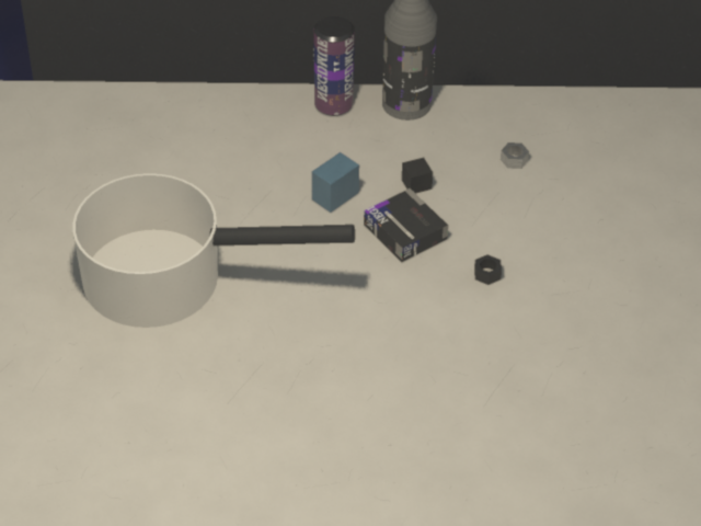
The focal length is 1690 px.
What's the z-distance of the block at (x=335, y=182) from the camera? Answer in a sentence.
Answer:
Seen from the camera, the block at (x=335, y=182) lies at a depth of 2.13 metres.
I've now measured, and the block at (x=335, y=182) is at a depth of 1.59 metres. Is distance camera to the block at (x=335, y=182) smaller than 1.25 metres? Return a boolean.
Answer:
False
